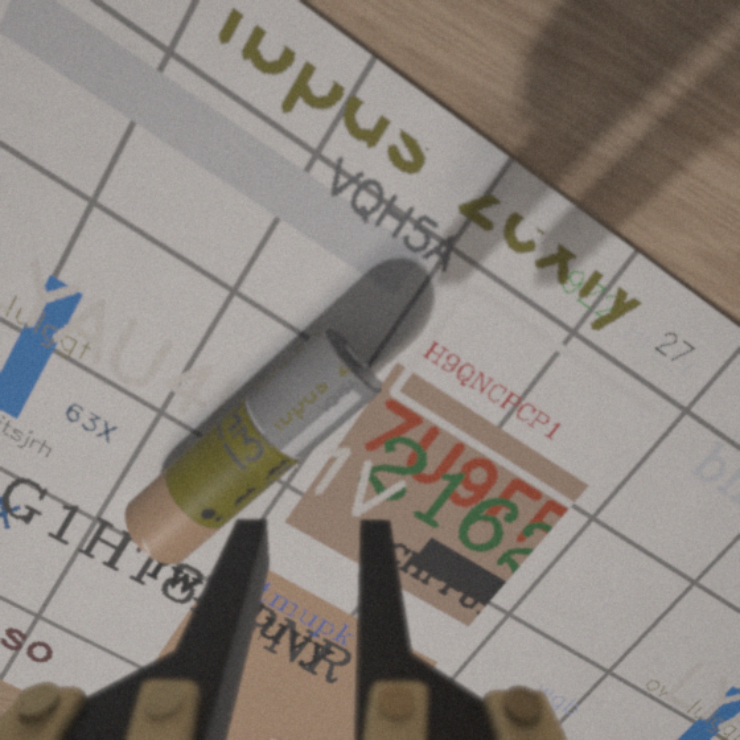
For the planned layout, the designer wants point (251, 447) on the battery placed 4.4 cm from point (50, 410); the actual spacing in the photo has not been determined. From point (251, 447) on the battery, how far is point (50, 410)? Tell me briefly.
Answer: The 3D distance between point (251, 447) on the battery and point (50, 410) comes to 6.1 cm.
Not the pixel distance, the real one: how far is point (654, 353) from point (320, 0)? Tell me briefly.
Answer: The segment joining point (654, 353) and point (320, 0) has a length of 11.7 cm.
